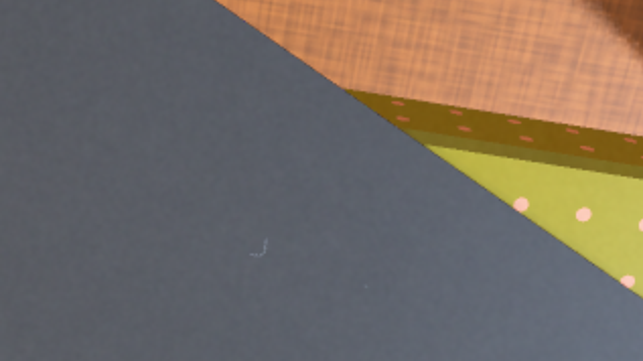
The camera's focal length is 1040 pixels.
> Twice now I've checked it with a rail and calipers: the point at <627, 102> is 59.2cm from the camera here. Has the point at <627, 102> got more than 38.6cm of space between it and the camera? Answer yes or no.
yes
